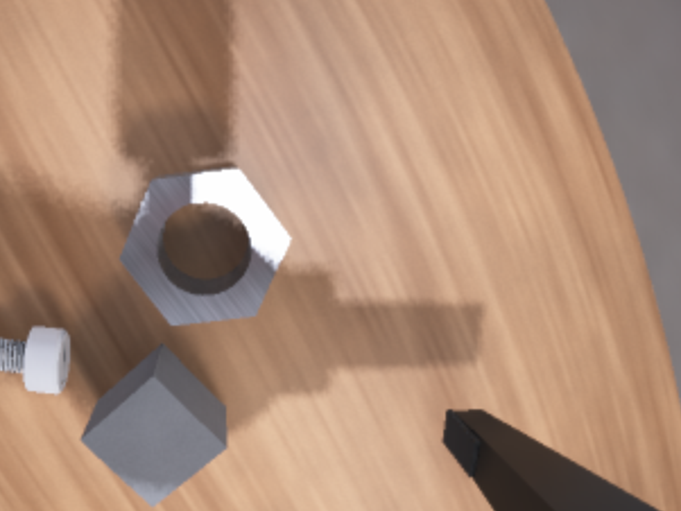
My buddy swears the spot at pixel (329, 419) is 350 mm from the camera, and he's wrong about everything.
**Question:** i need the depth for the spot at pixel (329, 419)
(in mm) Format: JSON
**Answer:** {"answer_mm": 203}

